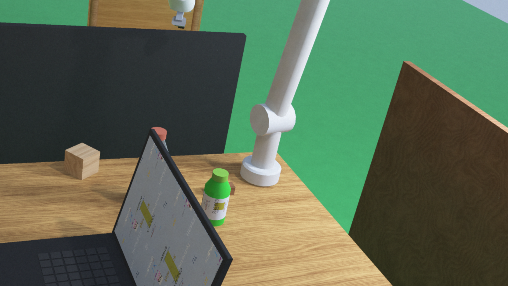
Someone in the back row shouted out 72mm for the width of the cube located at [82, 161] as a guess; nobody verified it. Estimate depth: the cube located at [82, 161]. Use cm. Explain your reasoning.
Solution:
Actual size ≈ 6.5 cm
Edges: (64, 159), (98, 162)
Size in the image = sqrt((98 - 64)^2 + (162 - 159)^2) = 34 px
Focal length ≈ 670 px
Distance = focal length * actual size / size in the image = 670 * 6.5 / 34 = 128.1 cm
